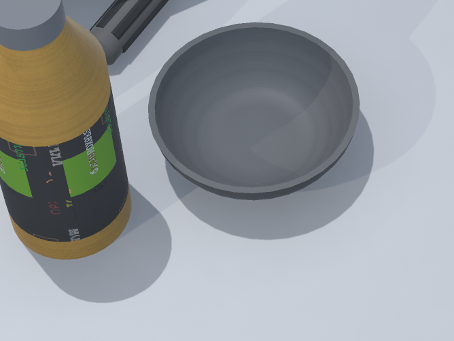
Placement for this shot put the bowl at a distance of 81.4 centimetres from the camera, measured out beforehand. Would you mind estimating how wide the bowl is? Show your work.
Depth: about 81.4 cm (as stated)
Edges: (148, 111), (359, 111)
Size in pixels = 359 - 148 = 211 px
Focal length: about 1690 px
Real size = depth * size in pixels / focal length = 81.4 * 211 / 1690 = 10.2 cm
